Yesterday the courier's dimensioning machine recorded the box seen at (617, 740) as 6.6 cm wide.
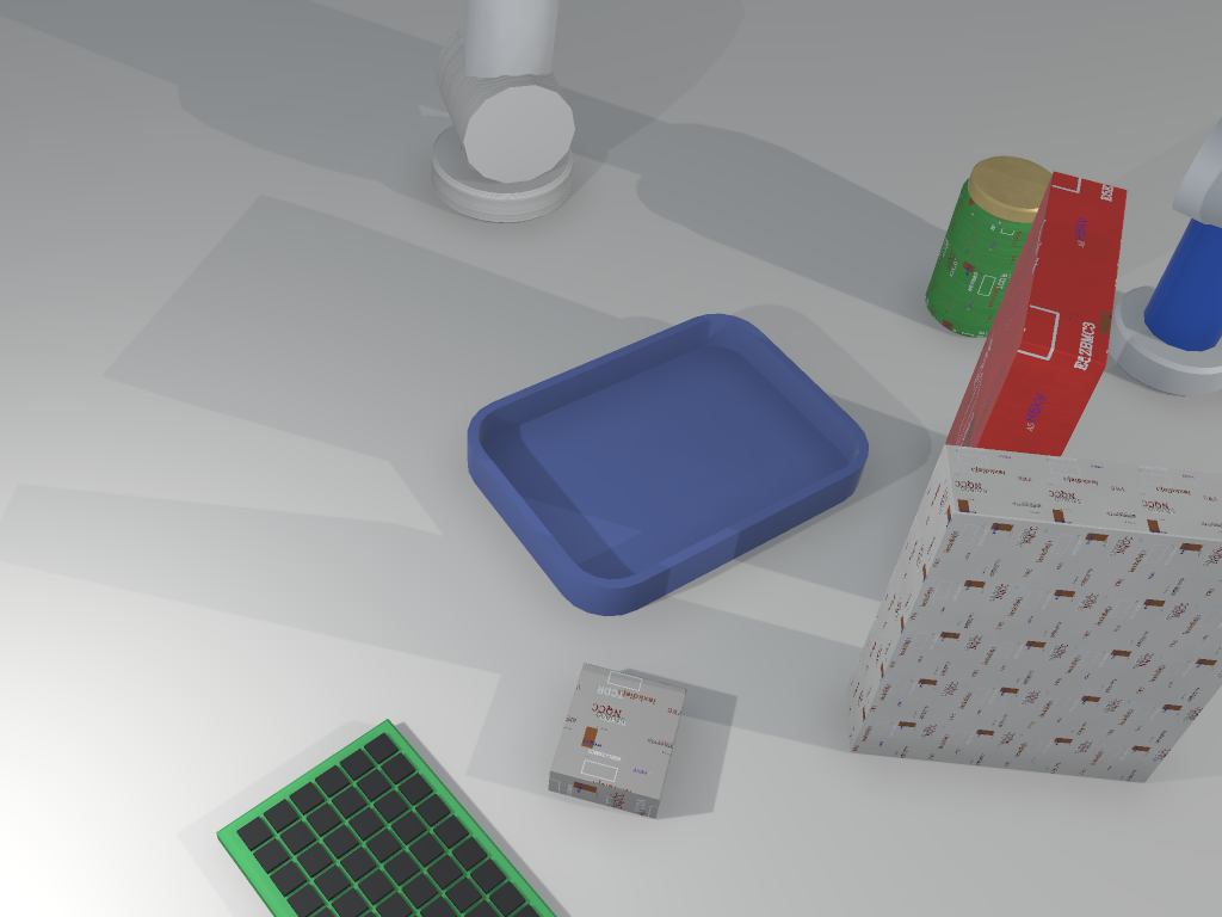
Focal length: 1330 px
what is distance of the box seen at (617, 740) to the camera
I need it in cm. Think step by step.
Real span = 6.6 cm (given)
Endpoints: (563, 726), (671, 754)
Span in pixels = sqrt((671 - 563)^2 + (754 - 726)^2) = 112 px
Depth = focal length * real span / span in pixels = 1330 * 6.6 / 112 = 78.4 cm
